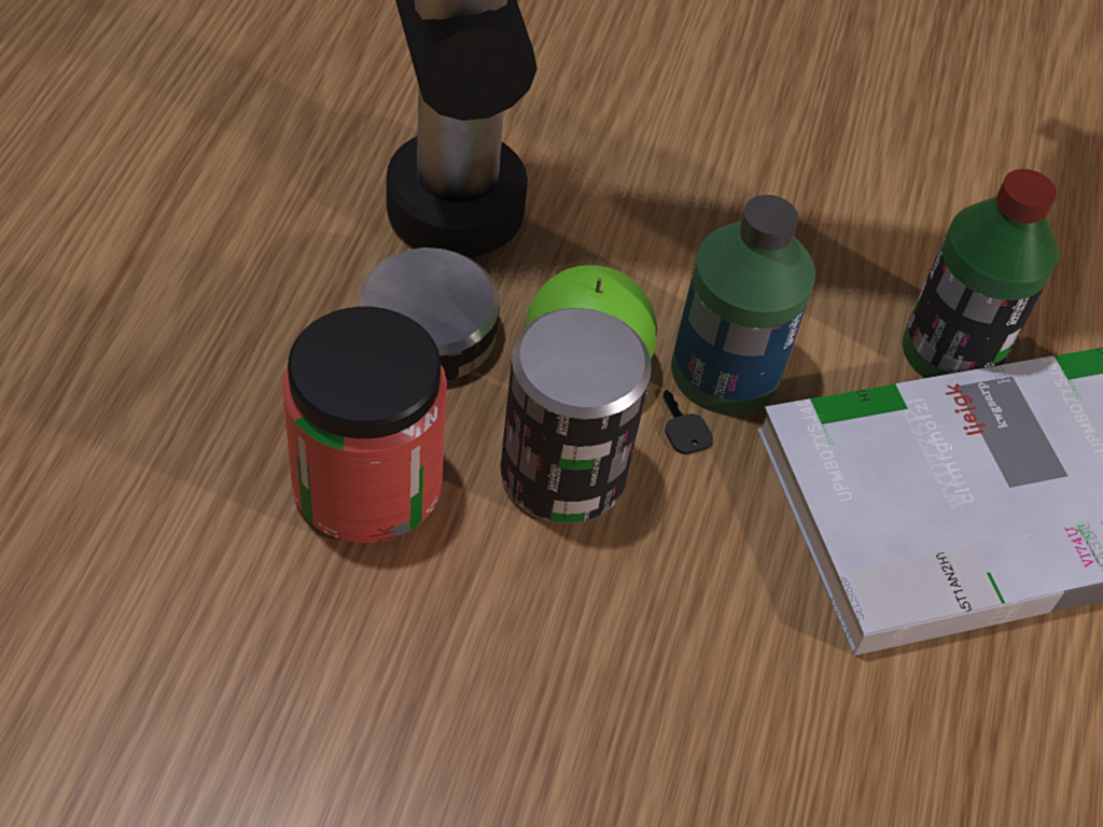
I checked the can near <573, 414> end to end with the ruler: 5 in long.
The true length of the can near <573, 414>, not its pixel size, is 5 in.
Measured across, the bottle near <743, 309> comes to 3 in.
